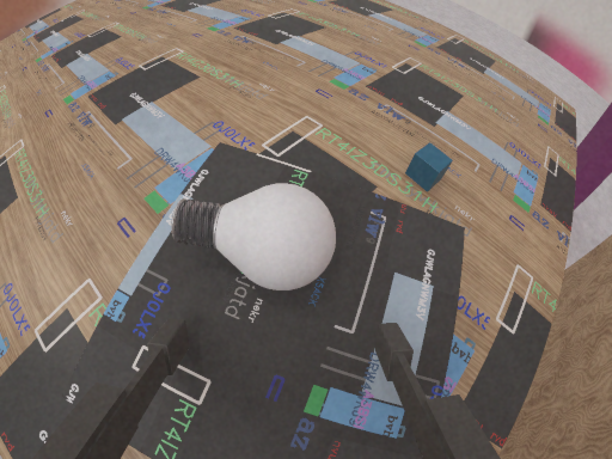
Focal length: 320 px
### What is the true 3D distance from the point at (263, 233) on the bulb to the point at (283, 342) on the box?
6.6 centimeters.

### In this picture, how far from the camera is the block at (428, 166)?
26.9 centimeters.

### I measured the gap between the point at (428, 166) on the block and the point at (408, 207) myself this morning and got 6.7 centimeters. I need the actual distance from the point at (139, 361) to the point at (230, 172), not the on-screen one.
14.5 centimeters.

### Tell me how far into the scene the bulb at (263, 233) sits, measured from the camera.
14.1 centimeters.

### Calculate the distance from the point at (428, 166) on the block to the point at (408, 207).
6.7 centimeters.

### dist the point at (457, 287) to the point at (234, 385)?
15.3 centimeters.

